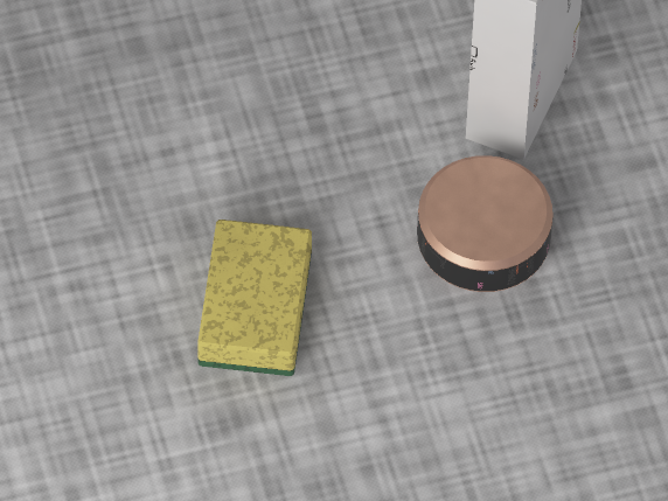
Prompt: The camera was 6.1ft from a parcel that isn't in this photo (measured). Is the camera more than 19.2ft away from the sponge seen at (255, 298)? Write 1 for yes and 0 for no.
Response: 0

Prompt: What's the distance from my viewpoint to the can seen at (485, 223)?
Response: 13ft

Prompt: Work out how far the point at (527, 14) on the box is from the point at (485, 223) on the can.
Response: 0.5ft

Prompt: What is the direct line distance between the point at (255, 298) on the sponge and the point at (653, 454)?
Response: 0.9ft

